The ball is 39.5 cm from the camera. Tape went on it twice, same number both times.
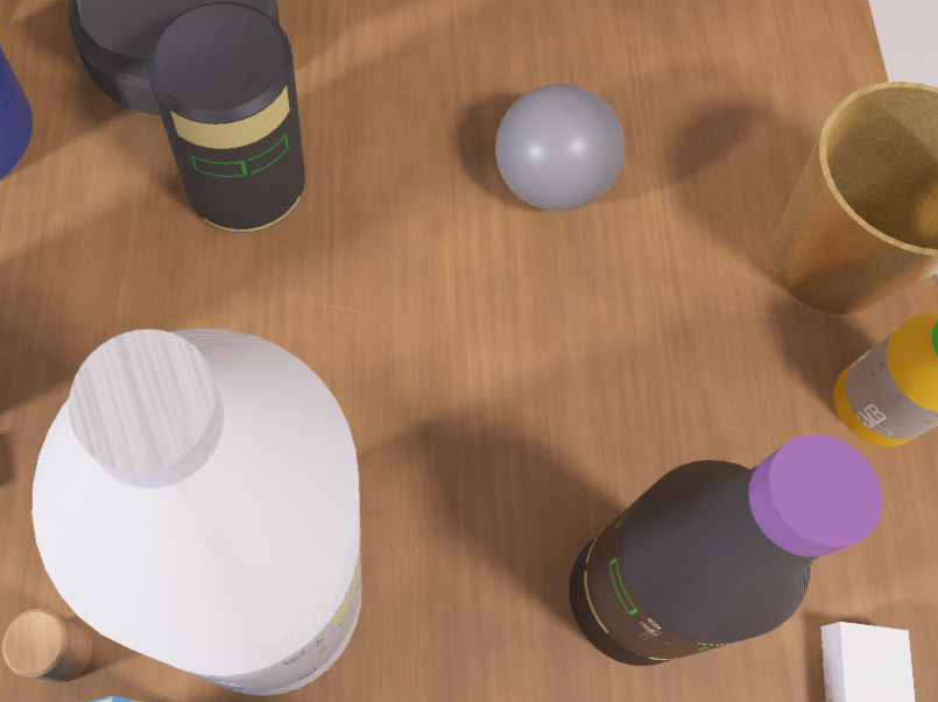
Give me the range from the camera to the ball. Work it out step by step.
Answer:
Depth = 39.5 cm (given)
No estimate is needed, so the answer is 39.5 cm.
